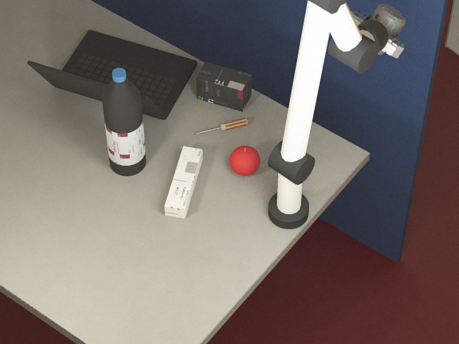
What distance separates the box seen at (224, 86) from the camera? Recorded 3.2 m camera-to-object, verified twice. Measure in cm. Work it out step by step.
Distance from the camera = 320.0 cm, as given
No estimate is needed, so the answer is 320.0 cm.
